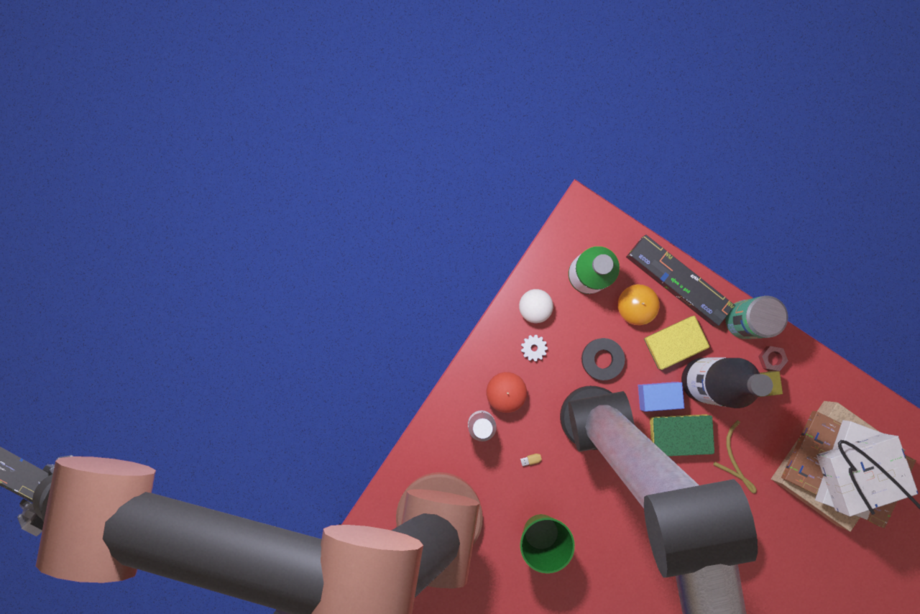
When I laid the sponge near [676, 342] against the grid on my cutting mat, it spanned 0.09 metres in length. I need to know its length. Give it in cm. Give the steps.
Actual size: about 9.0 cm, as given
No estimate is needed, so the answer is 9.0 cm.
